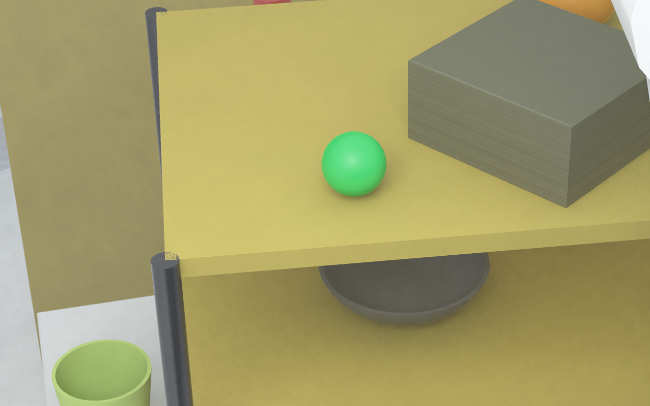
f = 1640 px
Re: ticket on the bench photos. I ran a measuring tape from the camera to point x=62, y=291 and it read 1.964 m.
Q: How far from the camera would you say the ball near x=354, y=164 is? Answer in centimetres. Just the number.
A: 109.3
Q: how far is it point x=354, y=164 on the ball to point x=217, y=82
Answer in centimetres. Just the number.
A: 20.6
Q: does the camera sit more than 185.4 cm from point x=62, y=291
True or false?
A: true
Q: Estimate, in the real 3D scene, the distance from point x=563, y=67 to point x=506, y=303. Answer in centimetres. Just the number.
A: 25
